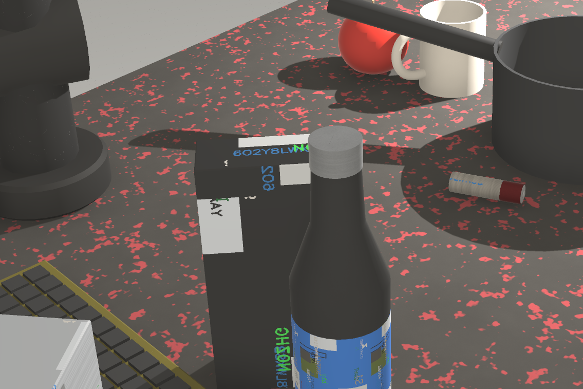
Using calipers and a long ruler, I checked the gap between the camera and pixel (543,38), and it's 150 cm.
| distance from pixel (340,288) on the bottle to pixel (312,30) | 101.4 cm |
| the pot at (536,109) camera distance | 134.2 cm |
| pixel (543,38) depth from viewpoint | 150 cm |
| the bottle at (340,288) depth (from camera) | 86.4 cm |
